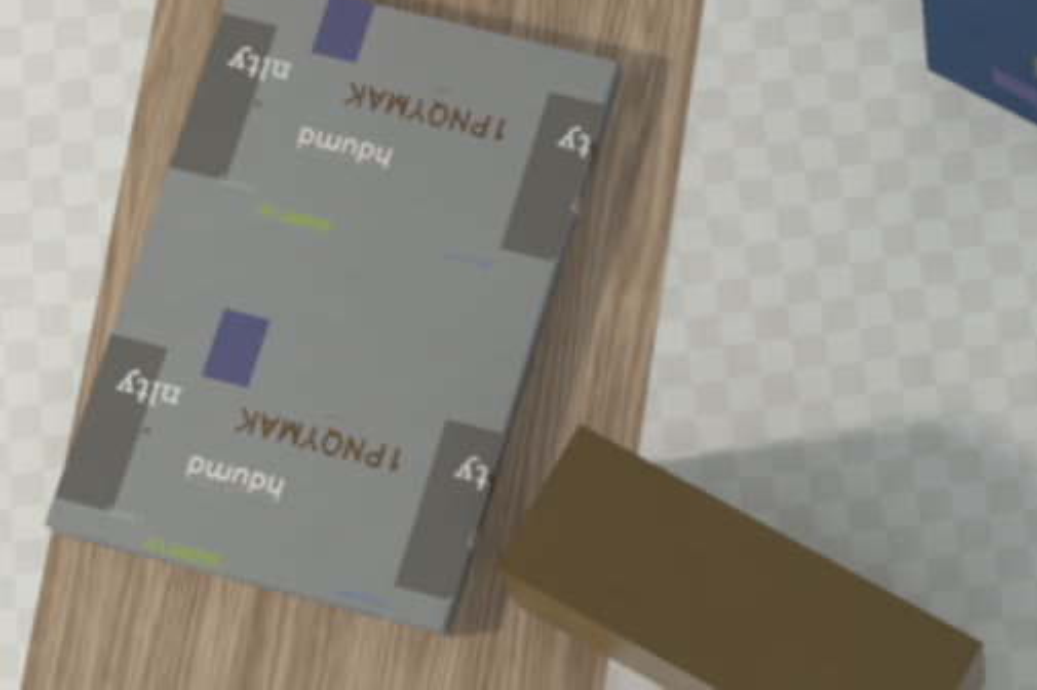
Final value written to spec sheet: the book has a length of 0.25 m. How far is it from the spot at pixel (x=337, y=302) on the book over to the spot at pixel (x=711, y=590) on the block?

Around 0.22 m

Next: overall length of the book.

0.25 m

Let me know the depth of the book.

Around 1.57 m

